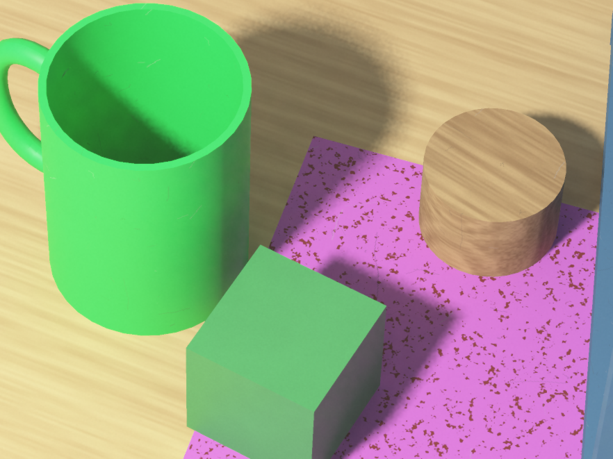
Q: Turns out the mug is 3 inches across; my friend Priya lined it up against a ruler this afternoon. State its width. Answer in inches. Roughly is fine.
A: 3
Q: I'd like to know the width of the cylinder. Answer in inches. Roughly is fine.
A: 2
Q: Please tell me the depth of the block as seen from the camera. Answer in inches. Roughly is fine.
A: 41
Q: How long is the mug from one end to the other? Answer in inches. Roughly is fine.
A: 5
